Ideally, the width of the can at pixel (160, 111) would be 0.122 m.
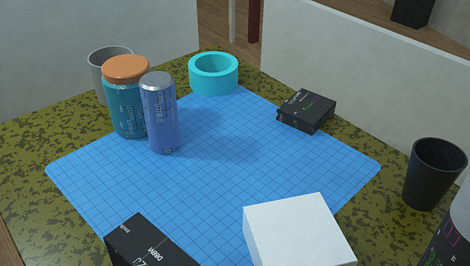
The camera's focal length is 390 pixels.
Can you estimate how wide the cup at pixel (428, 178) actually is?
approx. 0.063 m

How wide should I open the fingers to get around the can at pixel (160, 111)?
approx. 0.05 m

